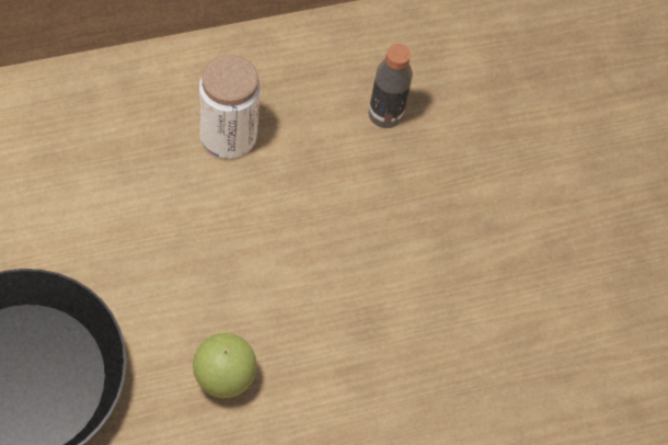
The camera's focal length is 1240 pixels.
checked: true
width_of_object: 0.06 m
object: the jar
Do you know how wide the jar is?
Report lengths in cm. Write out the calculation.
Real span = 6.0 cm (from the question)
So the width is 6.0 cm.
